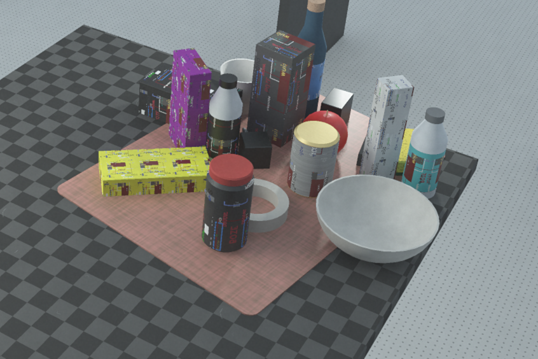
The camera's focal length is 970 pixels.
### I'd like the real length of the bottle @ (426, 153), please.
0.14 metres.

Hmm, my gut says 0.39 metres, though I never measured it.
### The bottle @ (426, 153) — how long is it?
0.14 metres.

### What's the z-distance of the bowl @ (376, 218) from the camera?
1.56 metres.

